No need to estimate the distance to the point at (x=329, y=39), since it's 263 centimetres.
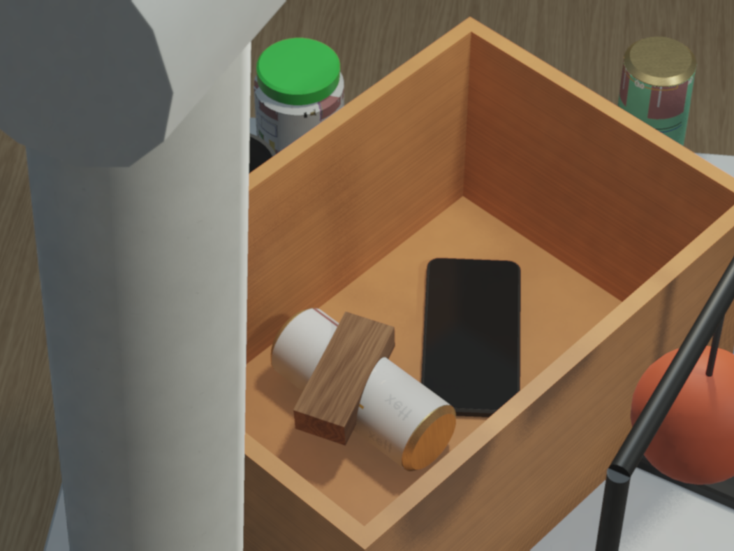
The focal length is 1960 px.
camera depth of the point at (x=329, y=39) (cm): 263
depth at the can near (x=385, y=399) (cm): 127
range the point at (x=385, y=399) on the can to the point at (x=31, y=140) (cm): 70
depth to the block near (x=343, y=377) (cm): 129
